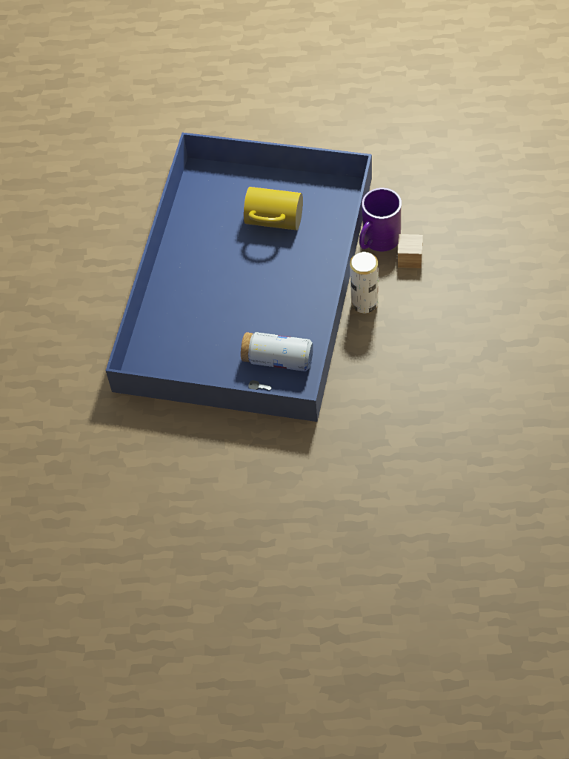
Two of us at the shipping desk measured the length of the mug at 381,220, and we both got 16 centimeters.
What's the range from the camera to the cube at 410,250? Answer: 364 centimeters
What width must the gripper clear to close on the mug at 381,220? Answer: 9 centimeters
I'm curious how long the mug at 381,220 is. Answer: 16 centimeters
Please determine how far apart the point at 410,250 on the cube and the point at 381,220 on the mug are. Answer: 11 centimeters
